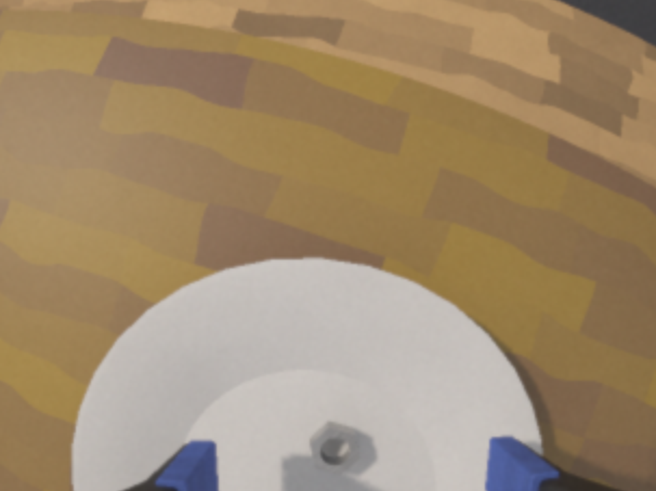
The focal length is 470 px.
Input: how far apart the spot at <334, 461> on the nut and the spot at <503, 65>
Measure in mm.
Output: About 170 millimeters
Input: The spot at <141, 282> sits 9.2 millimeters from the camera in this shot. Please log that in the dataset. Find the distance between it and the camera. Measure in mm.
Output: It looks closer to 166 millimeters, so I'd double-check that 9.2 millimeters.
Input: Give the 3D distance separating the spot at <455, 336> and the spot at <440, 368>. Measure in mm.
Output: About 13 millimeters
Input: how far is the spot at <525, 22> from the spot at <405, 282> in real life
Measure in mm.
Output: About 132 millimeters
